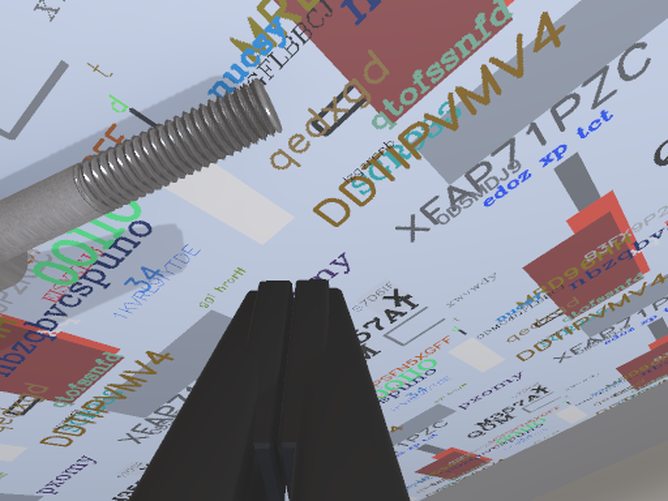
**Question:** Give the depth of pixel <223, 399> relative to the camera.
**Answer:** approximately 64 millimeters

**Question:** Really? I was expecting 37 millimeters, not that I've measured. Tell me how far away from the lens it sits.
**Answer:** approximately 64 millimeters

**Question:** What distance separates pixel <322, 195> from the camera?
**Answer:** approximately 125 millimeters

